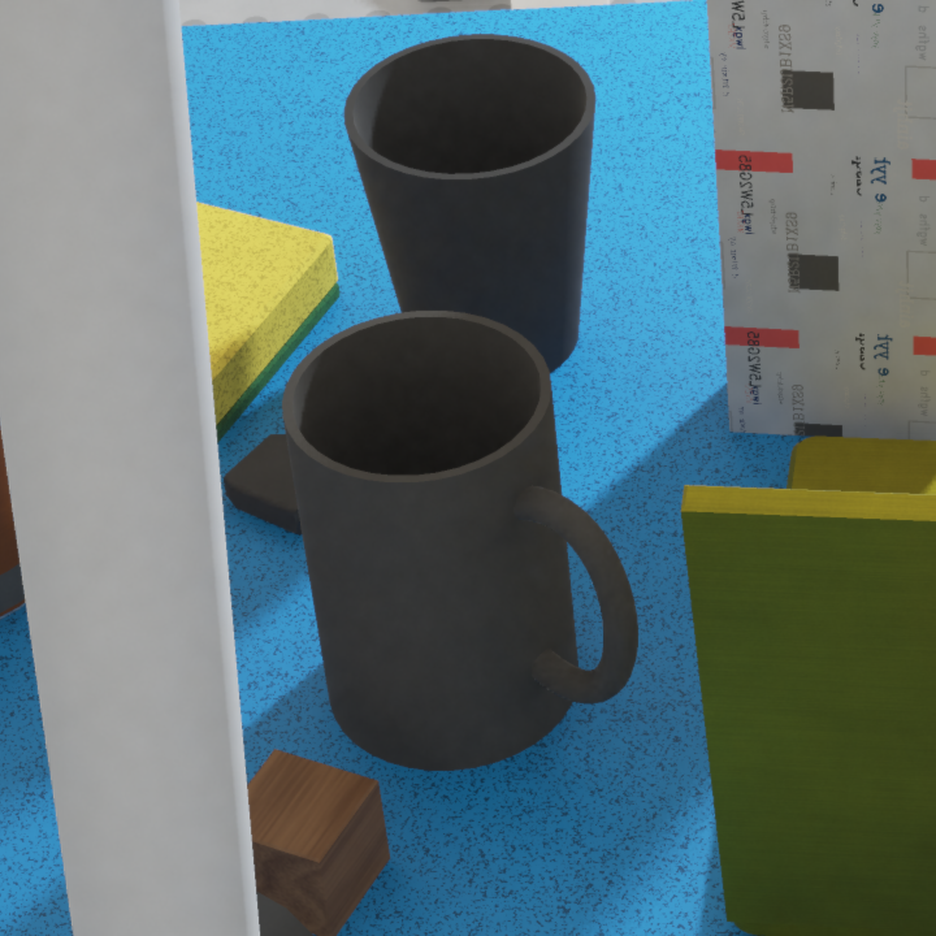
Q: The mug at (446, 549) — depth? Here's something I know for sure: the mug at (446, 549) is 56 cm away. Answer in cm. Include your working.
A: Distance: about 56.0 cm (your figure)
Answer: 56.0 cm
